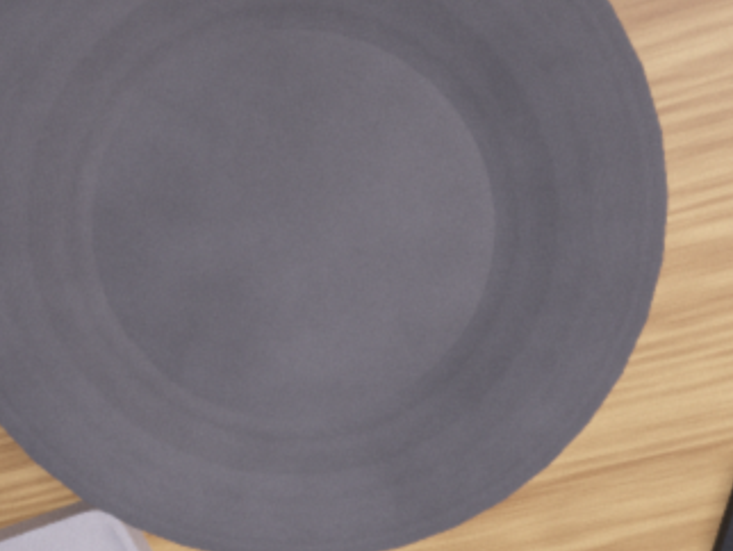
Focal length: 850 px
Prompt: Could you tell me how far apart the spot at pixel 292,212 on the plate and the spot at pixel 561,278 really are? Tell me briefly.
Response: Somewhere around 9 centimetres.

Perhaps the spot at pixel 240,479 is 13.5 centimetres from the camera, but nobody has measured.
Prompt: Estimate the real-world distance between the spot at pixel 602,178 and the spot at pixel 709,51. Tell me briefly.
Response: About 5.1 centimetres apart.

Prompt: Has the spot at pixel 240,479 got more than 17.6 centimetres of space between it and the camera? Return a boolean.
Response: True

